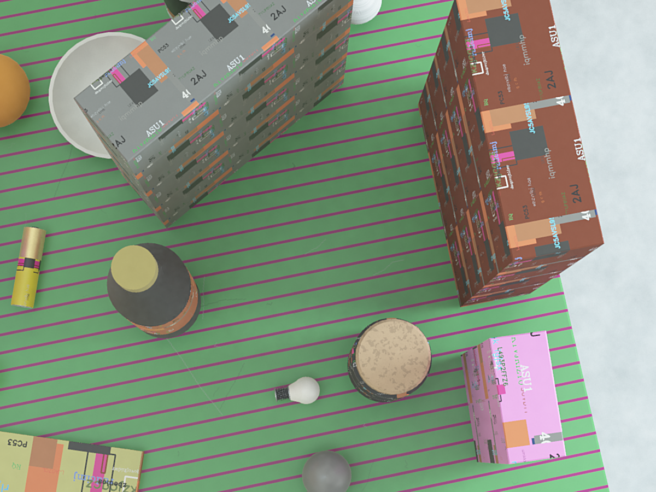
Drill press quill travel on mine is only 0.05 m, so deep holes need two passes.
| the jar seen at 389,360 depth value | 1.07 m. |
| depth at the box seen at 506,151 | 0.916 m. |
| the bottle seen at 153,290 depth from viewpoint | 1.003 m. |
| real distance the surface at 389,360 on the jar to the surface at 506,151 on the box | 0.222 m. |
